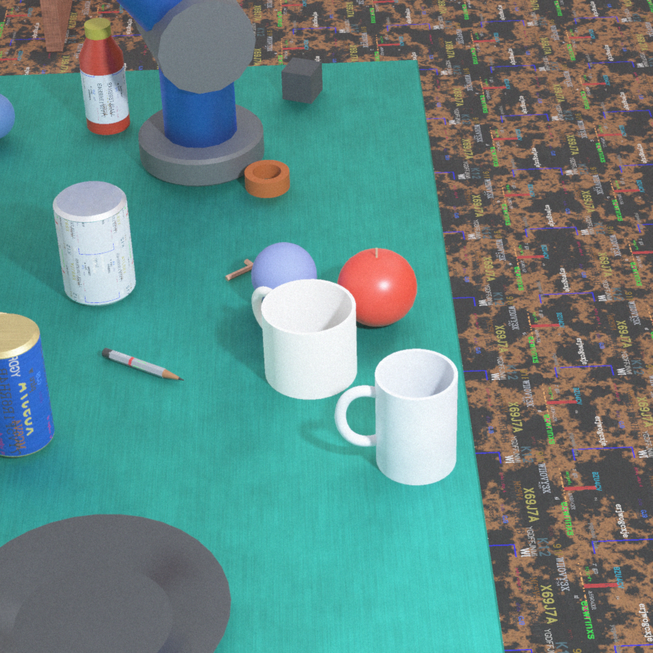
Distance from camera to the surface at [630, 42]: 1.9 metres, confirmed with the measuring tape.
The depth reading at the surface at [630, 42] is 1.9 metres.
